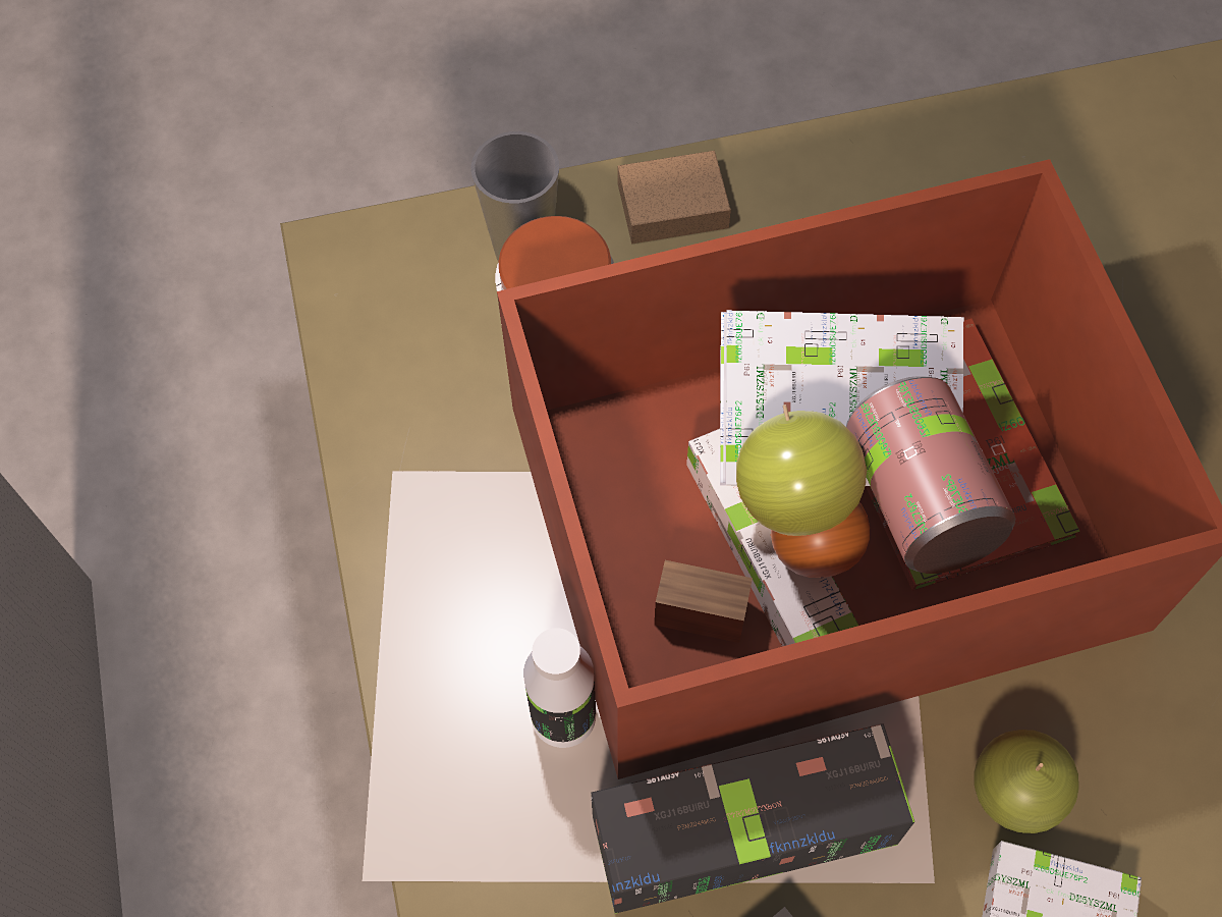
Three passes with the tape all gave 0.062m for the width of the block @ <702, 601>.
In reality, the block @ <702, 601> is 0.062m wide.
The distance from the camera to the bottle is 0.972m.
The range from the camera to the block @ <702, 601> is 1.067m.
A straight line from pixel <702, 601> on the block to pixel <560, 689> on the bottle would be 0.142m long.
